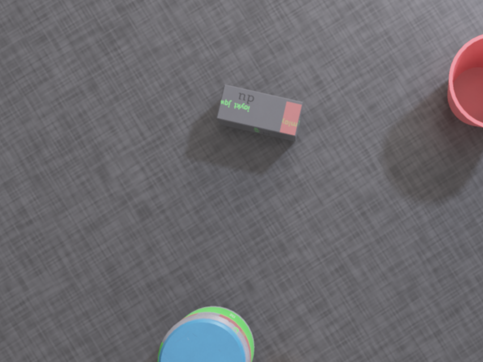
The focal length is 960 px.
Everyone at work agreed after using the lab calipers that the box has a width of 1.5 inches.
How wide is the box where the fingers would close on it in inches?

1.5 inches

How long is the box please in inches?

3.1 inches

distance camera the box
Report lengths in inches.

36.2 inches

